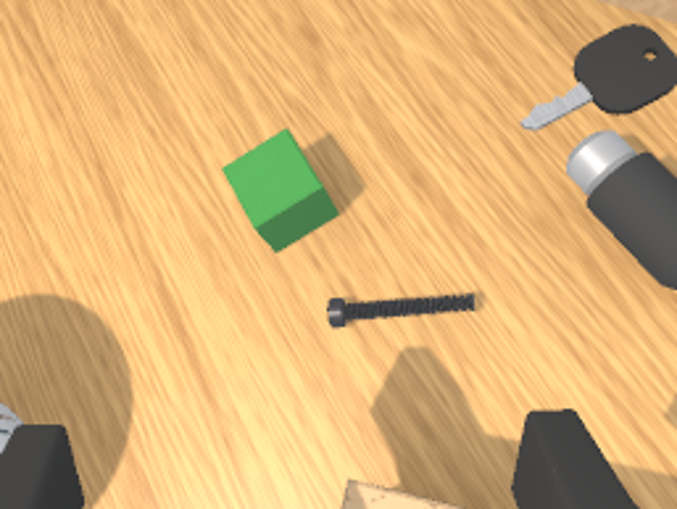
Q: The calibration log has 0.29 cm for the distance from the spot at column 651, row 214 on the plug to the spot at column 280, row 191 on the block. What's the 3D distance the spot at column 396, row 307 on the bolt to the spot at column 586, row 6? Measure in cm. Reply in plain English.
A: 12 cm or so.
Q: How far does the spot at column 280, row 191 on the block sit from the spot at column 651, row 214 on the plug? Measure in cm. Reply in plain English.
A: It looks closer to 10.4 cm, so I'd double-check that 0.29 cm.
